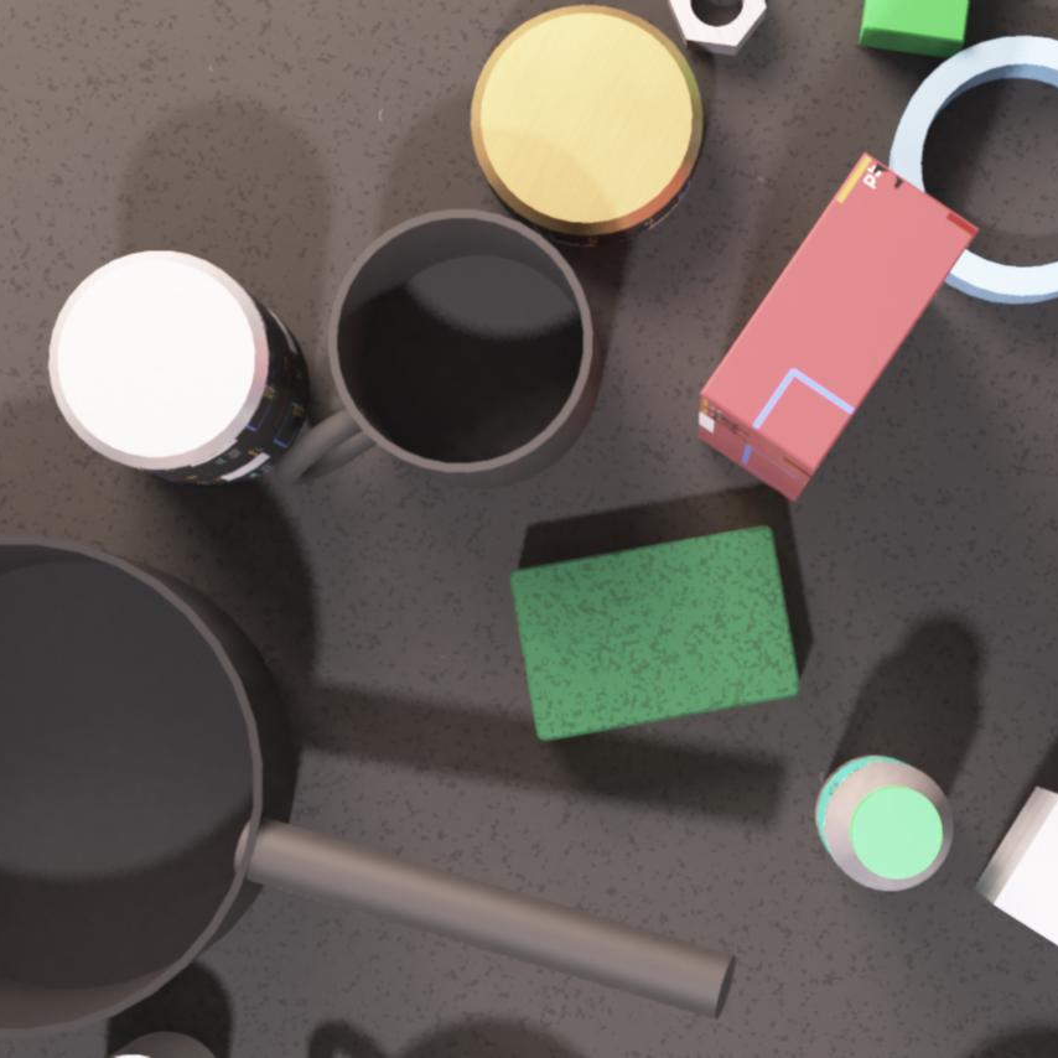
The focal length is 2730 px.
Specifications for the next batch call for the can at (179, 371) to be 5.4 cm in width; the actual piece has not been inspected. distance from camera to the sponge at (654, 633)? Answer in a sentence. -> I'd say 99 cm.
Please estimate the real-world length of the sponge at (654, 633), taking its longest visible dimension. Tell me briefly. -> Estimated 9.6 cm.
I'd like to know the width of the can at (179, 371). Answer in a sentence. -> My estimate is 7.3 cm.
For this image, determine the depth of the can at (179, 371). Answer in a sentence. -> It's 91.7 cm away.
